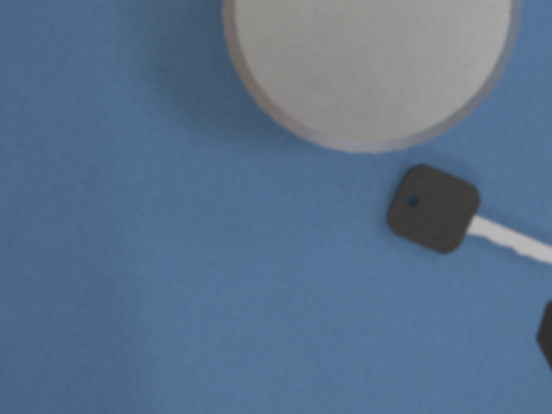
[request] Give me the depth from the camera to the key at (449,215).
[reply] roughly 28.8 centimetres
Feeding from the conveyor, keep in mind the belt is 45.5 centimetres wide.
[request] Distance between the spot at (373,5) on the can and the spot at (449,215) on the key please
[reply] roughly 8 centimetres
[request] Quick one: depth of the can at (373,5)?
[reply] roughly 24.3 centimetres
